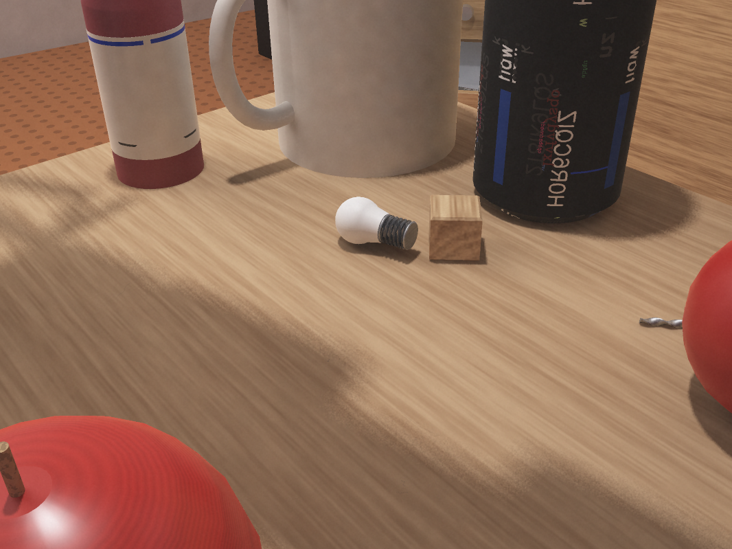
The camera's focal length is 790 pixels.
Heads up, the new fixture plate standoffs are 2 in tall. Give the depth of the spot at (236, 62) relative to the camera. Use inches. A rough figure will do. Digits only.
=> 95
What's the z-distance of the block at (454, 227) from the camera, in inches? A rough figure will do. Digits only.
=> 12
